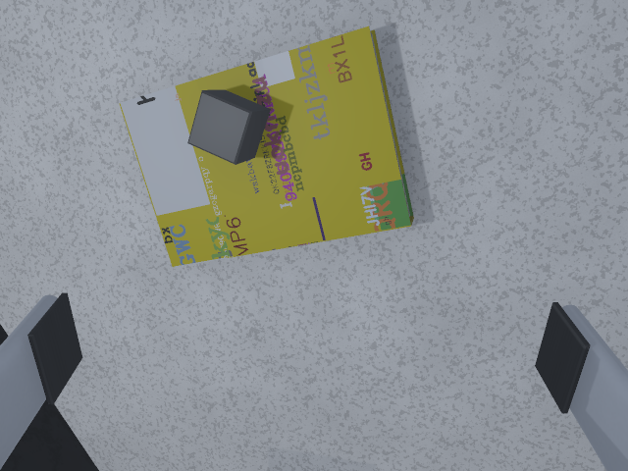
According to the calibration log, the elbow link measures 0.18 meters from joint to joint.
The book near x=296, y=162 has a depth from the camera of 0.325 meters.
